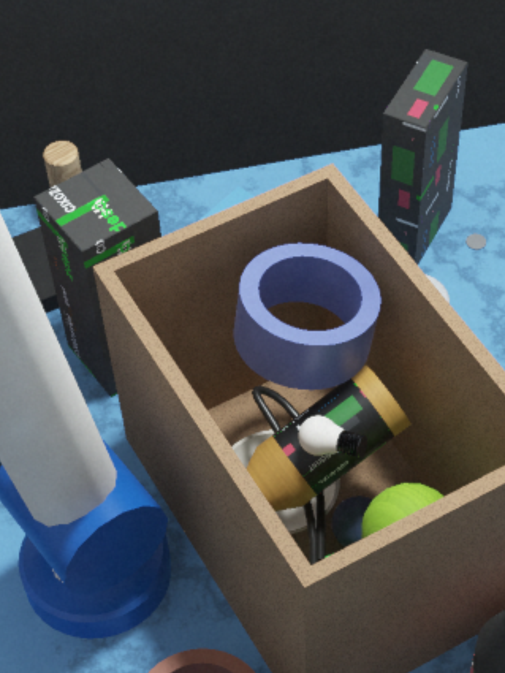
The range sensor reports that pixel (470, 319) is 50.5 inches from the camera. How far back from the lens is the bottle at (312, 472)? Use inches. about 41.2 inches
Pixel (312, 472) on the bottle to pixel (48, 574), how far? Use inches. about 8.8 inches
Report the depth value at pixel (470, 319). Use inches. 50.5 inches
